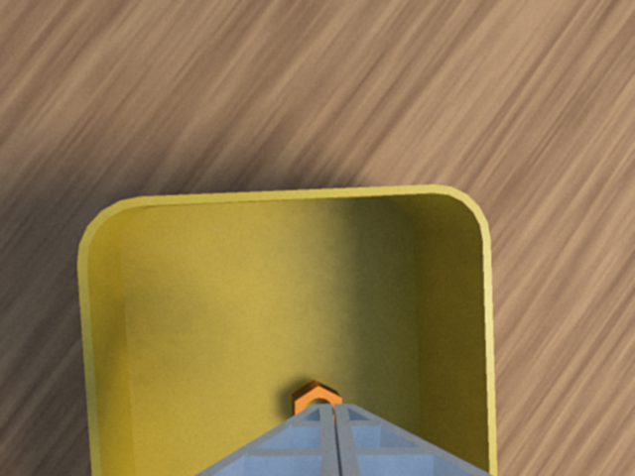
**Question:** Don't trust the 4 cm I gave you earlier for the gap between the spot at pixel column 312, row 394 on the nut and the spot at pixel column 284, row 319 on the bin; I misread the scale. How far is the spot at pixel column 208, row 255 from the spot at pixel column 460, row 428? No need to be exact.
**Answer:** Close to 10 cm.

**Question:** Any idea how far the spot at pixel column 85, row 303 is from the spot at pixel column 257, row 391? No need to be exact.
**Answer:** ~8 cm

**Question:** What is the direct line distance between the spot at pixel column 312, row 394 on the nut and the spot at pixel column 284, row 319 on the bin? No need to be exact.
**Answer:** That's roughly 3 cm.

